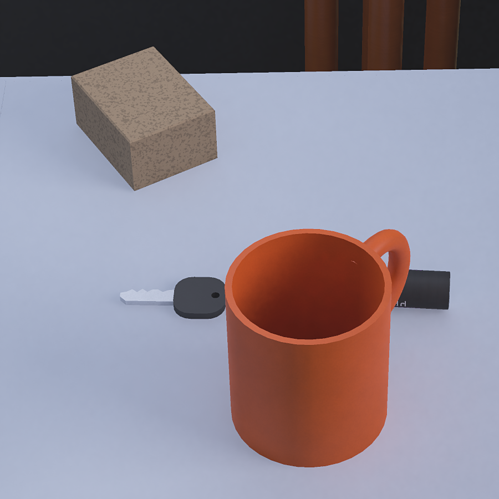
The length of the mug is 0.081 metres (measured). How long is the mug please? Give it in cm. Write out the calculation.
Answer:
Actual size ≈ 8.1 cm (from the question)
No estimate is needed, so the answer is 8.1 cm.
